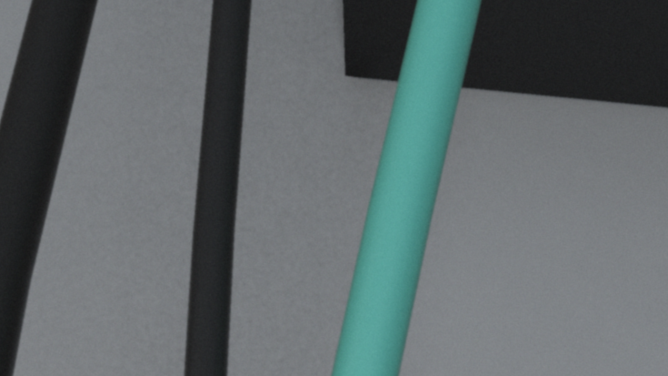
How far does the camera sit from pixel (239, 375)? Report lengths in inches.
19.2
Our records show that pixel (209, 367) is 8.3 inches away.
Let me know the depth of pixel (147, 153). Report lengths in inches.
21
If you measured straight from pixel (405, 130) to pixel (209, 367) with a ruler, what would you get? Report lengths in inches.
1.1
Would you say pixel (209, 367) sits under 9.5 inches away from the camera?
yes
